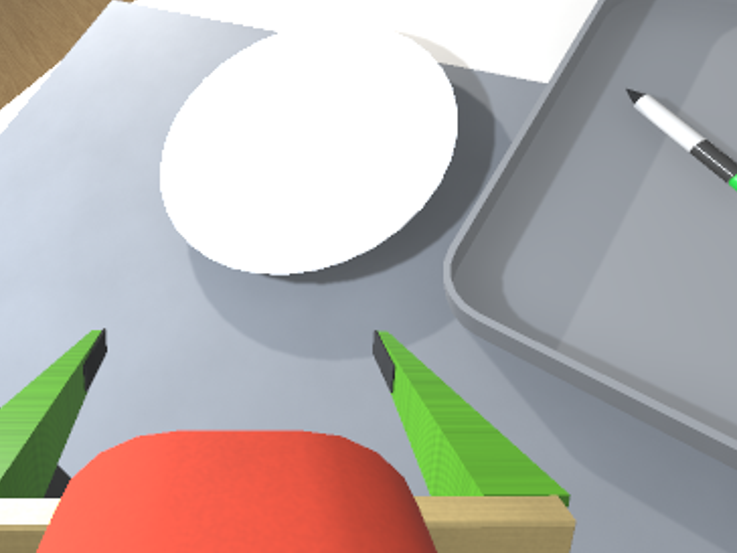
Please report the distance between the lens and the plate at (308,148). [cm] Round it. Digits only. 40
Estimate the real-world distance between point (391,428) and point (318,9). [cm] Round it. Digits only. 36
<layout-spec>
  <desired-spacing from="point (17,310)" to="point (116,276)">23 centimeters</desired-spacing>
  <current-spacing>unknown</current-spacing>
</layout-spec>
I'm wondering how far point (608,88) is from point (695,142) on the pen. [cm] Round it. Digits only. 6
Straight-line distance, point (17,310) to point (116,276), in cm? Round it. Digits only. 9
